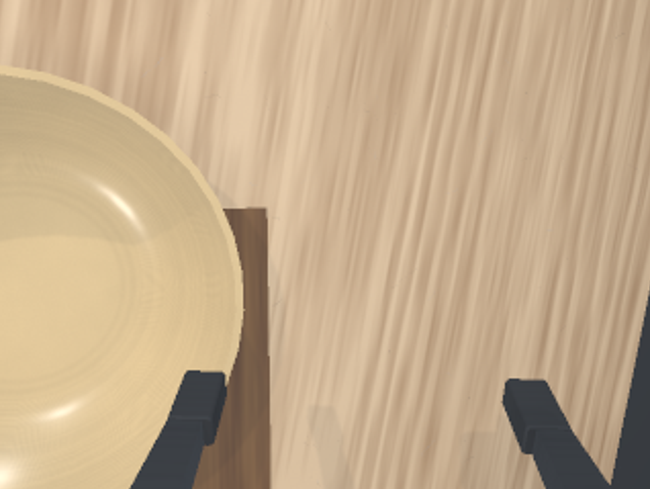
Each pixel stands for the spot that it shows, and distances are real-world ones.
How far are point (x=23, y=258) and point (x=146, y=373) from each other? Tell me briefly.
~67 mm
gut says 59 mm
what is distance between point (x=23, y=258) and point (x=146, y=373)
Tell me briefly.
67 mm or so.
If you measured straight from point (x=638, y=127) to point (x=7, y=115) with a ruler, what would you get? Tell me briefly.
~310 mm
